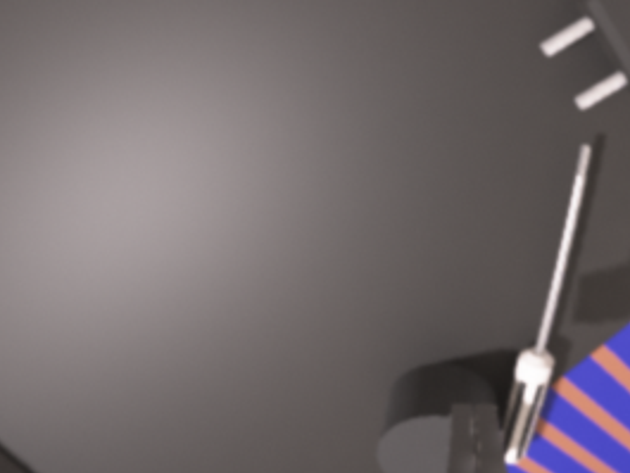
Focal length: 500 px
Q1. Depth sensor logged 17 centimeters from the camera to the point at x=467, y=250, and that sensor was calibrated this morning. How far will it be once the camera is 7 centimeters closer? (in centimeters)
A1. 10

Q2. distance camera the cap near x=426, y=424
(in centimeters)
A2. 16.7

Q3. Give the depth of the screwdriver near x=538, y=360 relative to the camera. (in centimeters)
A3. 16.6

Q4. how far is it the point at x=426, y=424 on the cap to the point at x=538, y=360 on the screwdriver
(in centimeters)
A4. 4.8

